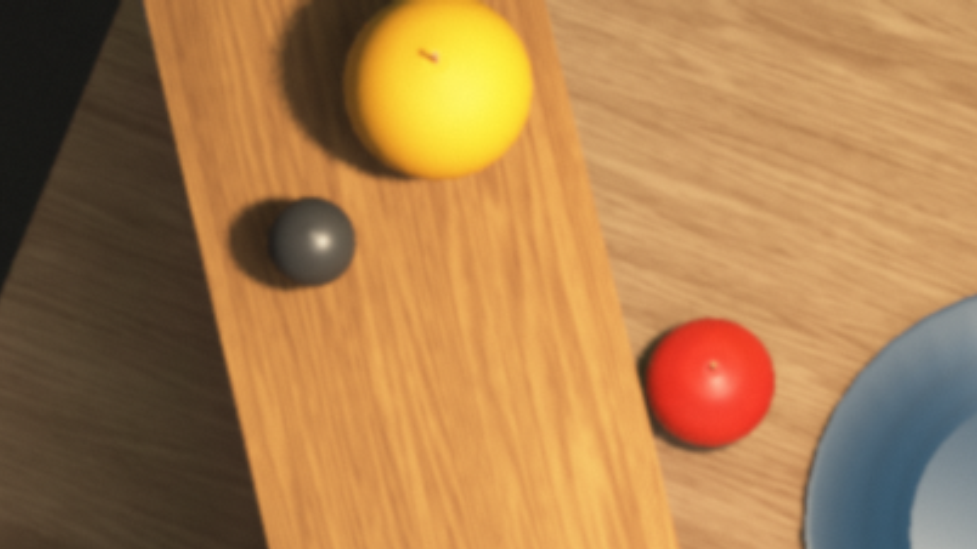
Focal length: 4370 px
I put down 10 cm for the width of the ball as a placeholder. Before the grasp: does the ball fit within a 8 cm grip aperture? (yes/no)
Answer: yes
